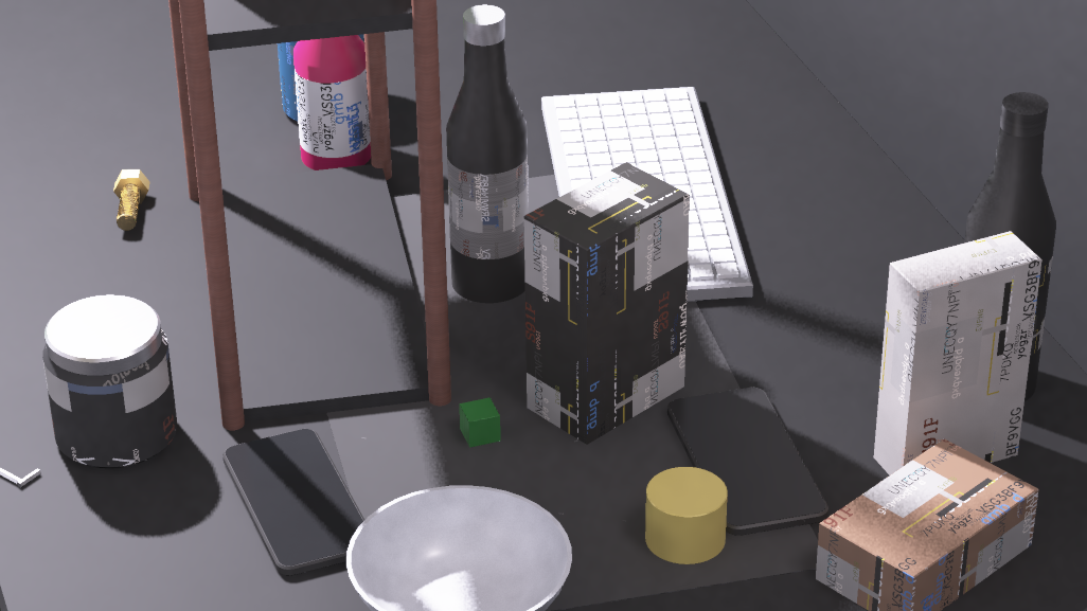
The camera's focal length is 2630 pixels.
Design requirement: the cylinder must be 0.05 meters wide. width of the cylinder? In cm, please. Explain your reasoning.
Depth: about 173.8 cm
Edges: (646, 514), (726, 517)
Size in pixels = sqrt((726 - 646)^2 + (517 - 514)^2) = 80 px
True size = depth * size in pixels / focal length = 173.8 * 80 / 2630 = 5.3 cm
